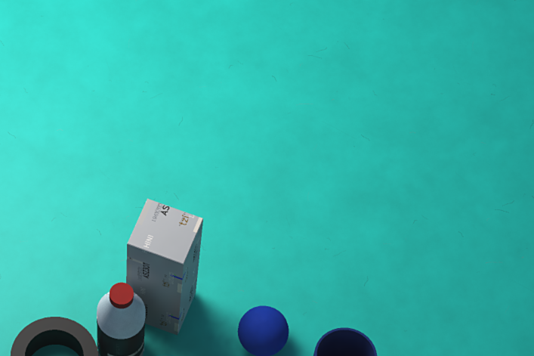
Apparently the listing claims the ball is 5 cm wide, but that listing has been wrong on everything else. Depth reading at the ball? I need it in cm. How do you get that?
Physical span ≈ 6.5 cm
Opposite edges: (245, 349), (281, 313)
Span in the image = √((281 - 245)² + (349 - 313)²) = 51 px
Focal length ≈ 1850 px
Depth = focal length · physical span / span in the image = 1850 · 6.5 / 51 = 235.8 cm
